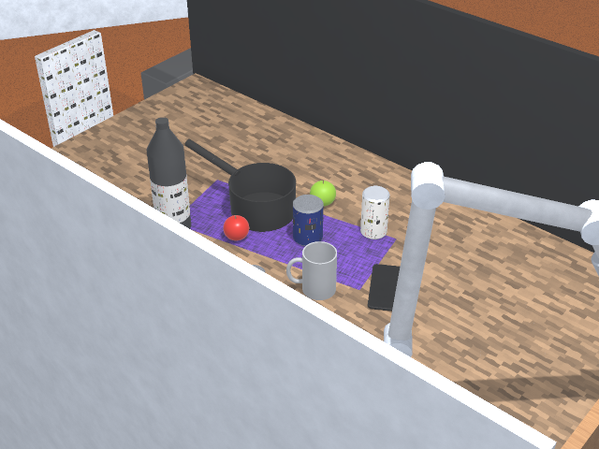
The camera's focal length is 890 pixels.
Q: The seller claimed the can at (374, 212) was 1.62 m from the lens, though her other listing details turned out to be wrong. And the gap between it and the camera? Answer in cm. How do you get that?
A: True size ≈ 13.2 cm
Edges: (373, 239), (376, 186)
Size in the image = √((376 - 373)² + (239 - 186)²) = 53 px
Depth = focal length × true size / size in the image = 890 × 13.2 / 53 = 221.7 cm
